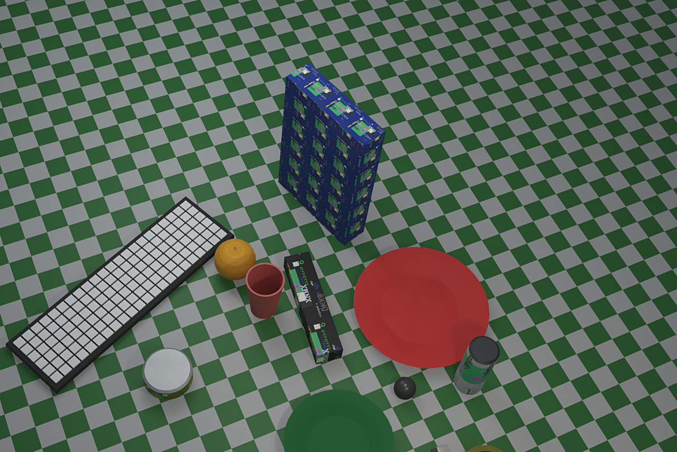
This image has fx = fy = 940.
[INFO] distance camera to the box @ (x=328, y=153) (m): 1.65
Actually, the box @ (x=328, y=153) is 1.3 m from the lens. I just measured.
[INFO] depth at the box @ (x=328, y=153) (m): 1.3
